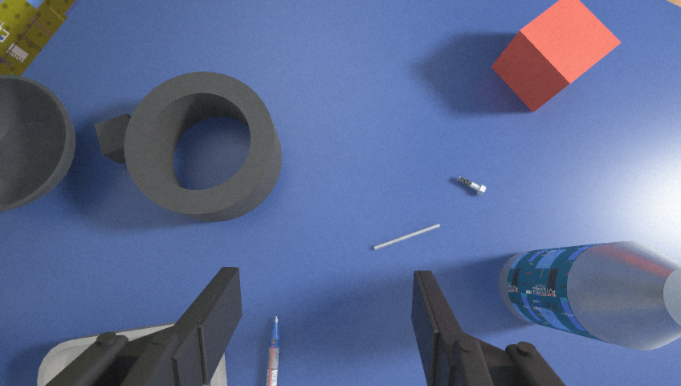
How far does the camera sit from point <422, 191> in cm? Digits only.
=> 34.2
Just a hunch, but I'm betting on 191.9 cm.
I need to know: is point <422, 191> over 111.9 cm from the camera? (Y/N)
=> N
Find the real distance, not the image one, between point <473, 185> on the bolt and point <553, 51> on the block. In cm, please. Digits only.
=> 11.9
